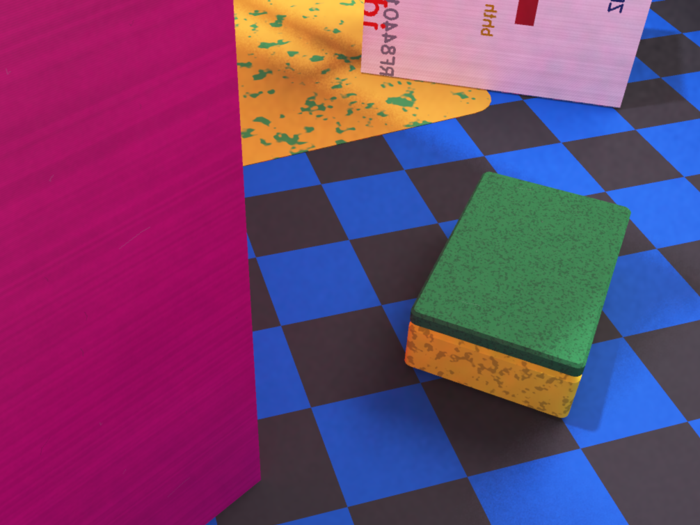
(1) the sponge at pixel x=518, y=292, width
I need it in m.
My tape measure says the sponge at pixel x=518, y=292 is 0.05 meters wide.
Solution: 0.05 meters
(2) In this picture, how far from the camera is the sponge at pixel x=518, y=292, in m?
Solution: approx. 0.251 meters
